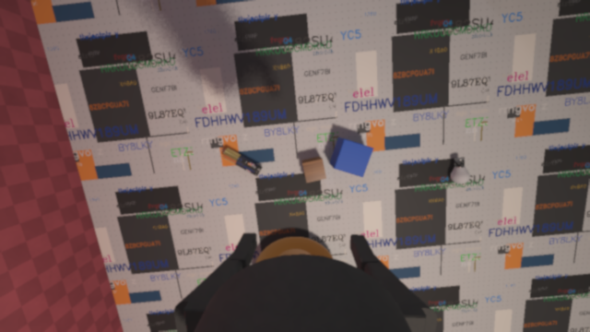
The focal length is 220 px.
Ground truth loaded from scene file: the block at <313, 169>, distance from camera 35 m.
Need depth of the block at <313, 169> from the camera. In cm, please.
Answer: About 35 centimetres, going by the photo. Is 35 m a typo?
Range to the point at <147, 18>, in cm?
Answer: It's about 34 centimetres away.
